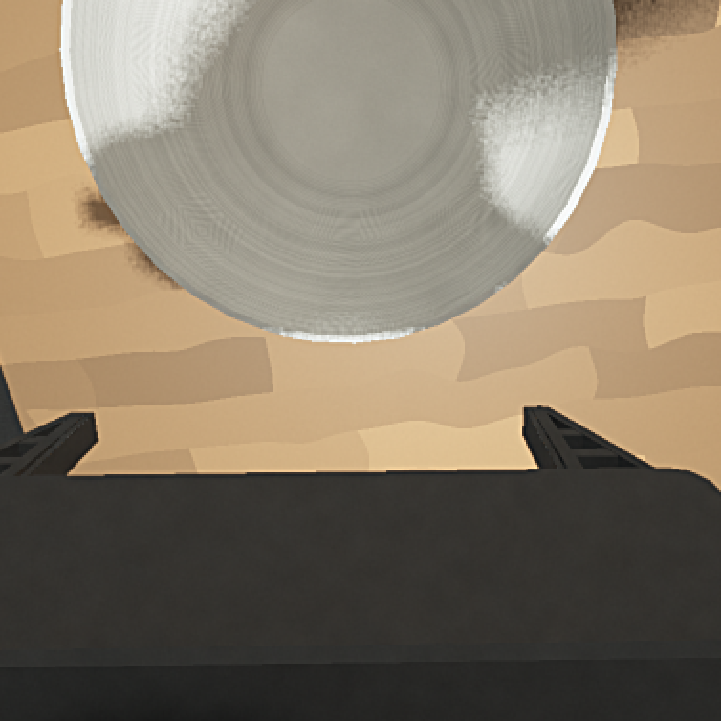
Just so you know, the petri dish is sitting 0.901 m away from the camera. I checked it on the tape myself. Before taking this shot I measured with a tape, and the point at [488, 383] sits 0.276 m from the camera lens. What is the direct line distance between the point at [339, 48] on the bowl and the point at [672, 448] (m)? ~0.227 m
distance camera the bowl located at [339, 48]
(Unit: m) ~0.224 m
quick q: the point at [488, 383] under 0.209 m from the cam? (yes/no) no
